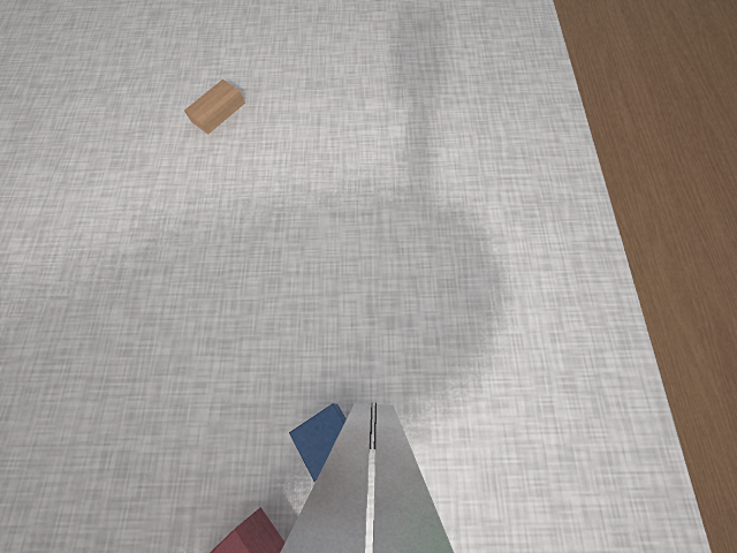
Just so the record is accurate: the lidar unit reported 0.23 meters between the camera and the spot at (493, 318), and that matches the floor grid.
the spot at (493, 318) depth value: 0.23 meters
